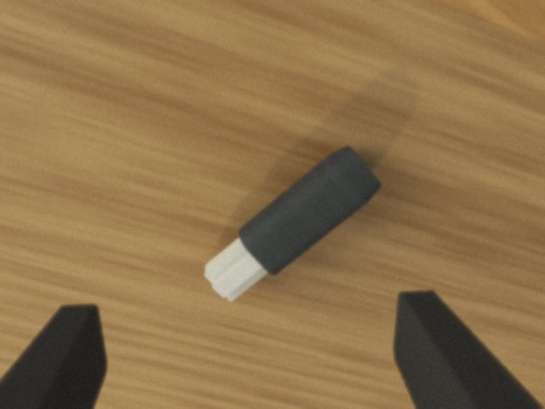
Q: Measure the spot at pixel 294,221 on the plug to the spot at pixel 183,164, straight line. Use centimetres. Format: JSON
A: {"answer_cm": 3.6}
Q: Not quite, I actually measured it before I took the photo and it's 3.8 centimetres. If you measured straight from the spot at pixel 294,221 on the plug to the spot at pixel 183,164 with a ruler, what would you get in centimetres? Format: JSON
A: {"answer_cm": 3.8}
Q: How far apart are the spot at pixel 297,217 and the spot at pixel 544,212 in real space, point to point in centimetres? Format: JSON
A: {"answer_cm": 8.6}
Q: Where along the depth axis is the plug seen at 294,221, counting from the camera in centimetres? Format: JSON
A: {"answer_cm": 13.9}
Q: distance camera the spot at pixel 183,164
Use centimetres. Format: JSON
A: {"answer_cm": 14.5}
